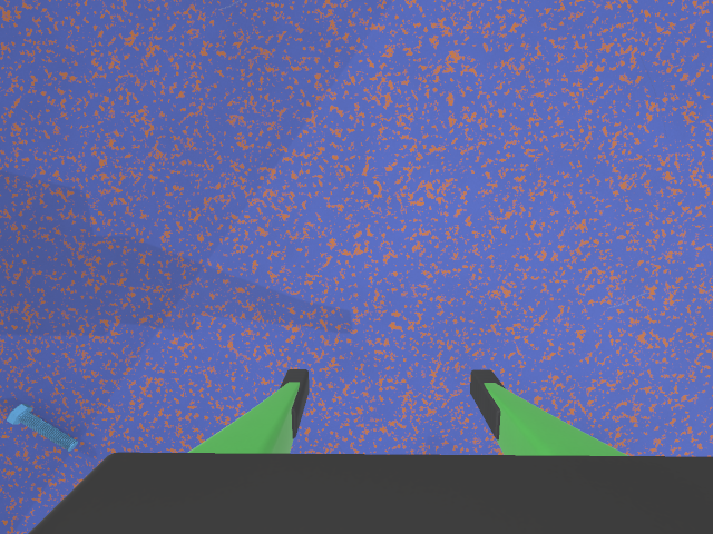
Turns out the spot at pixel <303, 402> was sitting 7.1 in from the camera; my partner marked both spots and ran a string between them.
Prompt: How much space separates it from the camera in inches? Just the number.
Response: 7.1

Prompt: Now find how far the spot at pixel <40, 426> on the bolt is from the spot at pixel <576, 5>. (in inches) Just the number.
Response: 16.9

